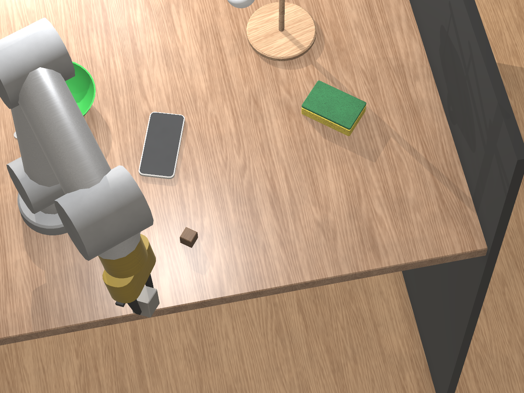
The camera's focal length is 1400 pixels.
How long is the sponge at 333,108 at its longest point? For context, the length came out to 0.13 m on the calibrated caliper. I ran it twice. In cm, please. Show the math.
Real span = 13.0 cm (from the question)
So the length is 13.0 cm.
